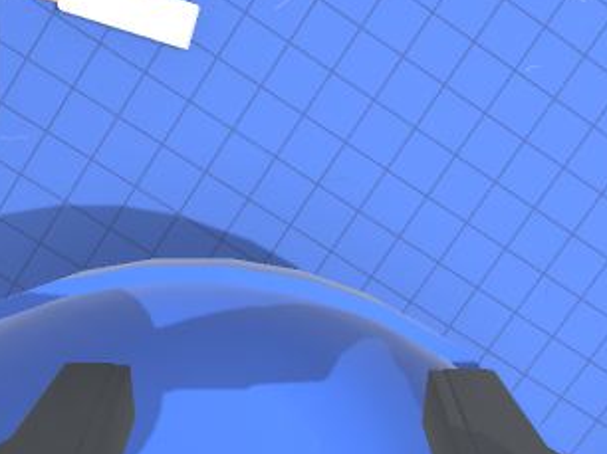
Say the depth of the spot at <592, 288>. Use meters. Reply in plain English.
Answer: About 0.17 m.
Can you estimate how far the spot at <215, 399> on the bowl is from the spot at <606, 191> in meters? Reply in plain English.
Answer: ~0.13 m
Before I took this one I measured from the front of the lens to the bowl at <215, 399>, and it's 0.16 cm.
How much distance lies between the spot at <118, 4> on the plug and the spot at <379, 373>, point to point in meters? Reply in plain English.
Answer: Looks like 0.11 m.
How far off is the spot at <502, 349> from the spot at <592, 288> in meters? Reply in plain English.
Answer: I'd say 0.03 m.
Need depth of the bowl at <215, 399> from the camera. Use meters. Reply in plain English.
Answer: Roughly 0.16 m. The 0.16 cm figure must have the wrong number or unit.
